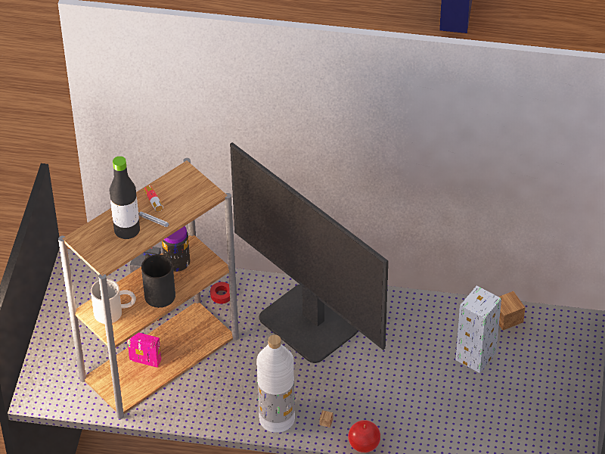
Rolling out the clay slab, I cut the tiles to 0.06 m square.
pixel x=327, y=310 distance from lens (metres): 5.21
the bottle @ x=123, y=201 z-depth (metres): 4.58
